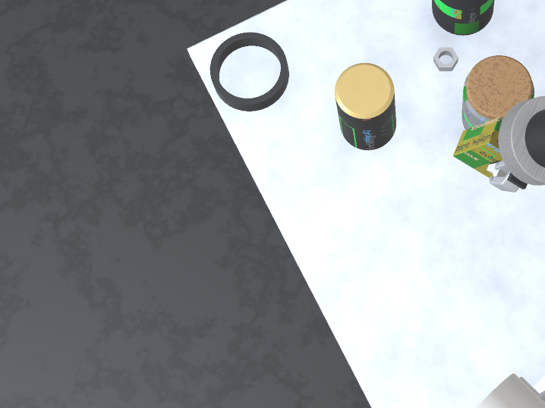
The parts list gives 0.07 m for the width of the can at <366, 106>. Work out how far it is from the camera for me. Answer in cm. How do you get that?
Real span = 7.0 cm, as given
Edge pixels: (337, 108), (394, 104)
Span in pixels = √((394 − 337)² + (108 − 104)²) = 57 px
Focal length ≈ 1530 px
Distance from the camera = focal length × real span ÷ span in pixels = 1530 × 7.0 ÷ 57 = 187.9 cm
